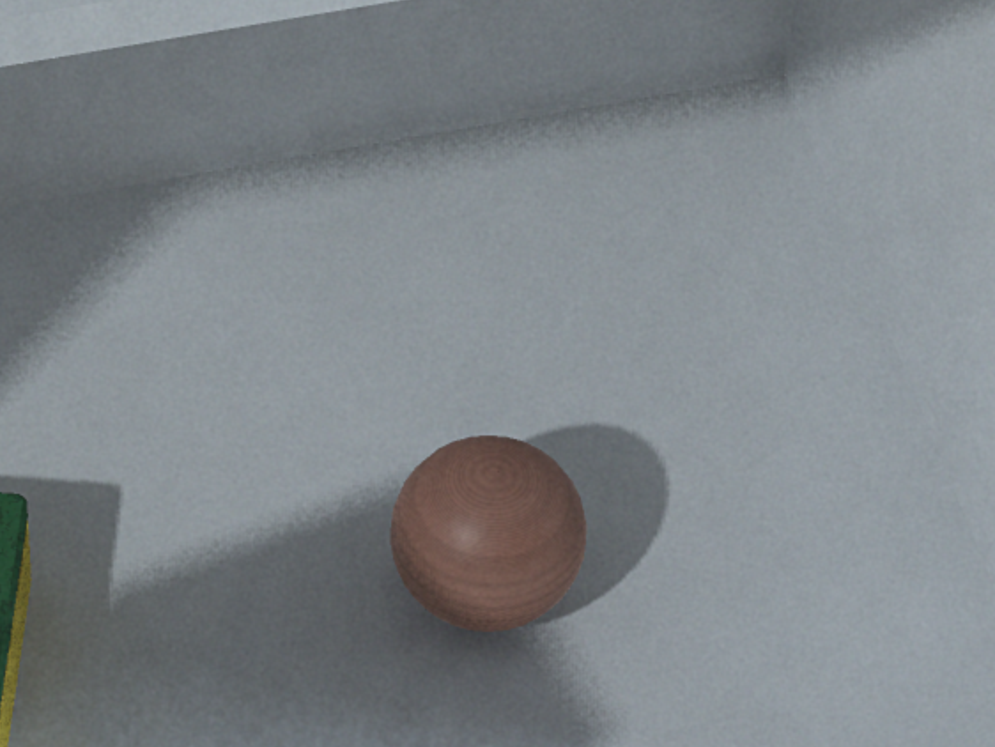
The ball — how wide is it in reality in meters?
It measures about 0.042 m.
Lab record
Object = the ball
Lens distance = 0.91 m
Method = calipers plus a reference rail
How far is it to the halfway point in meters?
Going by the figure you gave, it's 0.455 m.
